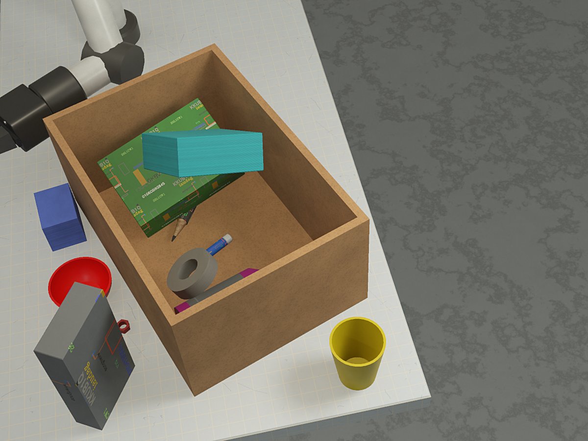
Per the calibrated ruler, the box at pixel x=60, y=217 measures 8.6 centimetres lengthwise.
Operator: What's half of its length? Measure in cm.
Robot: Going by the figure you gave, it's 4.3 cm.
